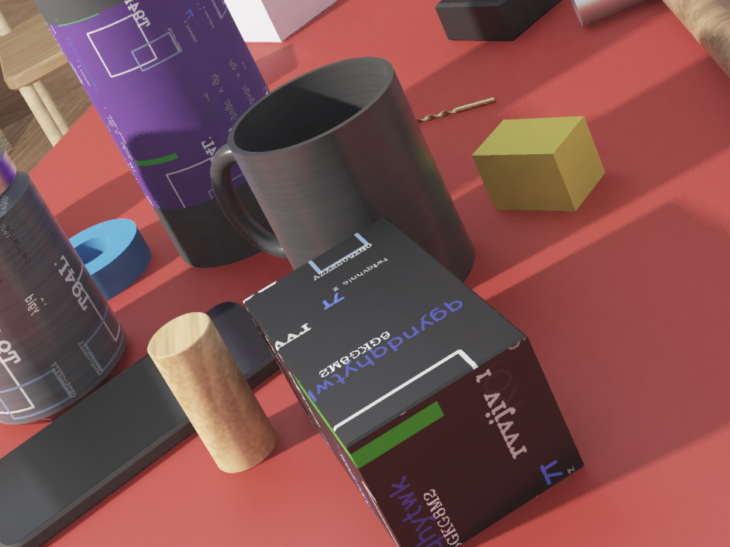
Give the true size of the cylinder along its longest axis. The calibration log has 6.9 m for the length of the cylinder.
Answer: I think there's been a mix-up: it looks like 6.9 cm, not 6.9 m.
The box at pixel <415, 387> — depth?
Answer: 39.4 cm
